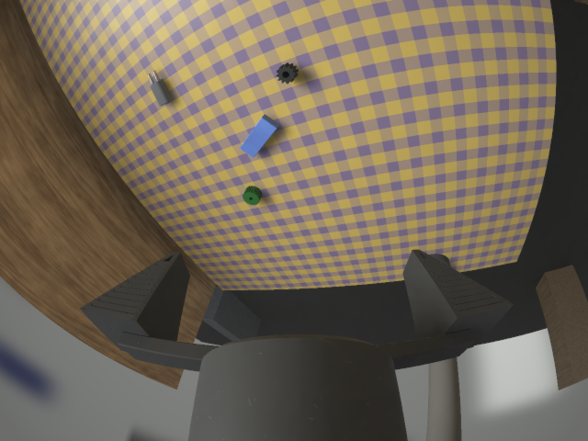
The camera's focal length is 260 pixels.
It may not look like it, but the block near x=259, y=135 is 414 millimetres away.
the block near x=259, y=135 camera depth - 414 millimetres
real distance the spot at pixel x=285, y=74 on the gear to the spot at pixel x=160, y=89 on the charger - 228 millimetres
